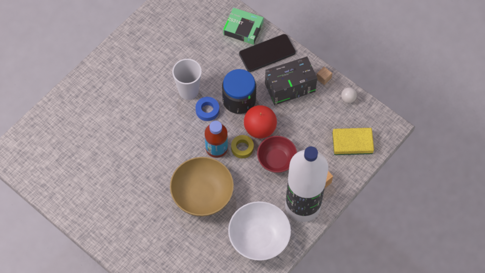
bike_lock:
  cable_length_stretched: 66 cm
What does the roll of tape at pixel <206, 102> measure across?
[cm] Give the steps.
Depth ≈ 256.4 cm
Edge pixels: (195, 109), (219, 109)
Span in the image = 219 - 195 = 24 px
Focal length ≈ 1000 px
True span = depth * span in the image / focal length = 256.4 * 24 / 1000 = 6.2 cm
